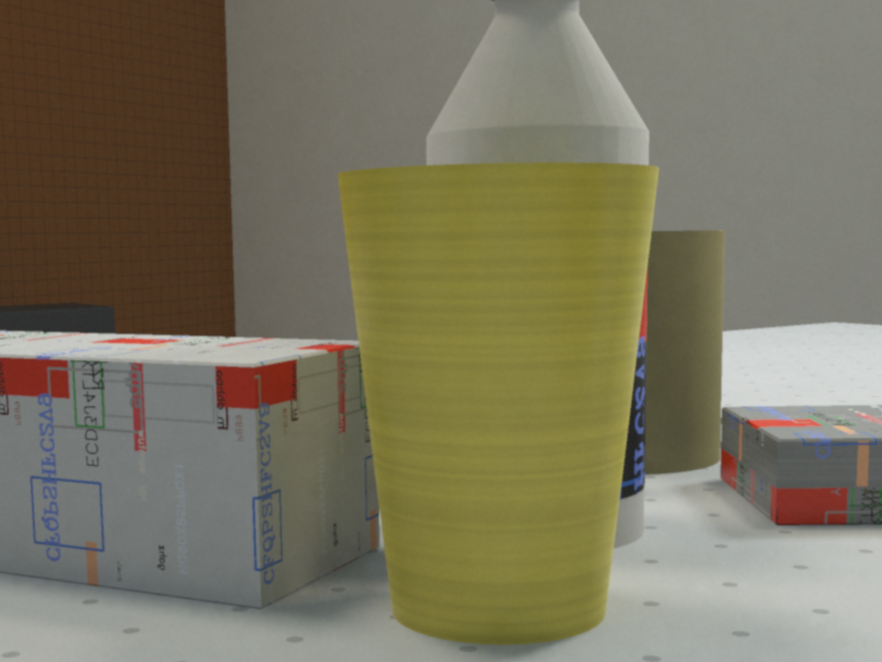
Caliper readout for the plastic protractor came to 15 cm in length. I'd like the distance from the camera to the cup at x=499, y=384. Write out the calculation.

Actual size ≈ 11.2 cm
Edge pixels: (498, 163), (498, 644)
Size in pixels = 644 - 163 = 481 px
Focal length ≈ 1220 px
Distance from the camera = focal length * actual size / size in pixels = 1220 * 11.2 / 481 = 28.4 cm
